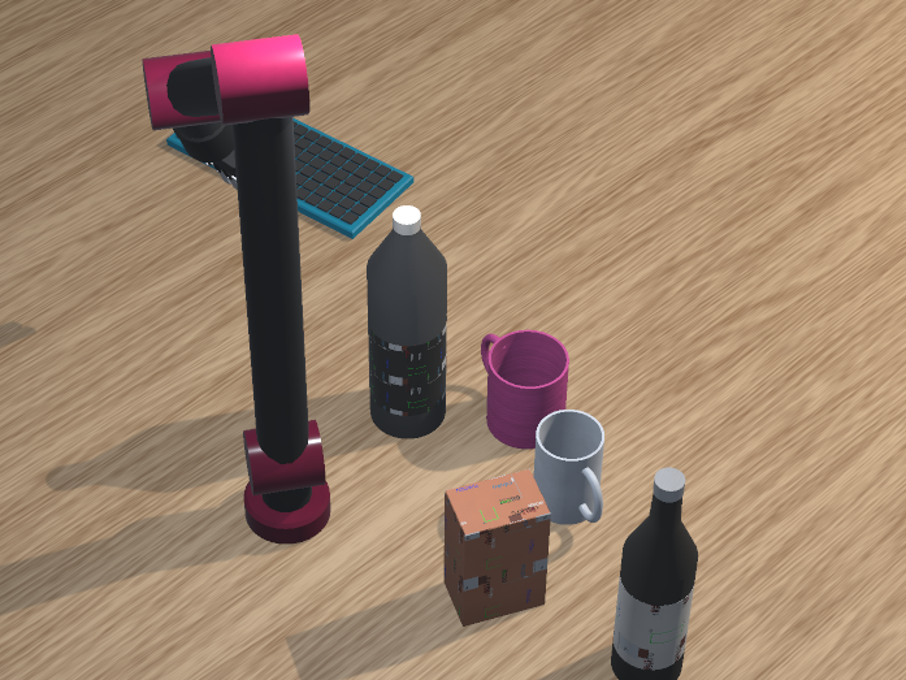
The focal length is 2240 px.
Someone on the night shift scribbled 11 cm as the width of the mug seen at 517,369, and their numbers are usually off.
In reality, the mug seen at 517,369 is 9 cm wide.
